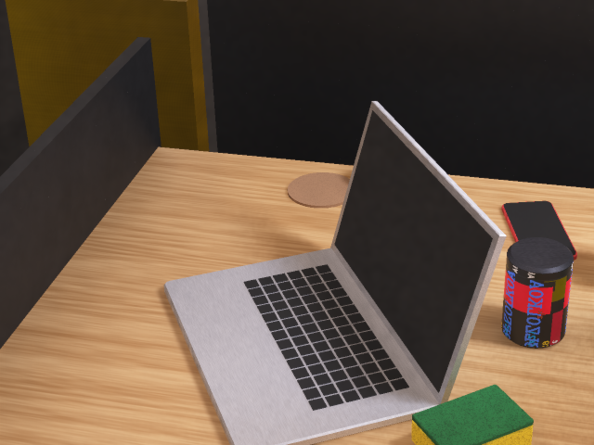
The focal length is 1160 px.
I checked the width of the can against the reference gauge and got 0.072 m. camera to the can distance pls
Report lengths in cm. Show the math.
True span ≈ 7.2 cm (as stated)
Endpoints: (504, 289), (569, 296)
Span in the image = sqrt((569 - 504)^2 + (296 - 289)^2) = 65 px
Distance from the camera = focal length * true span / span in the image = 1160 * 7.2 / 65 = 128.5 cm
